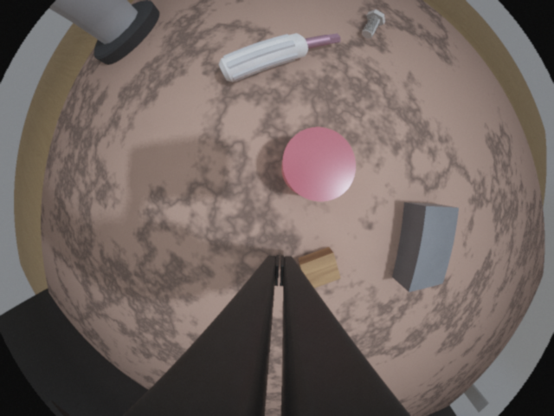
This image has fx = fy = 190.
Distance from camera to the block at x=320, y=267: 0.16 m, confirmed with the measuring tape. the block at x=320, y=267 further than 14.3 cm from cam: yes
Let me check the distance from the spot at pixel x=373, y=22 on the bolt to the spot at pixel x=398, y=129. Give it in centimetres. approximately 14.1 cm
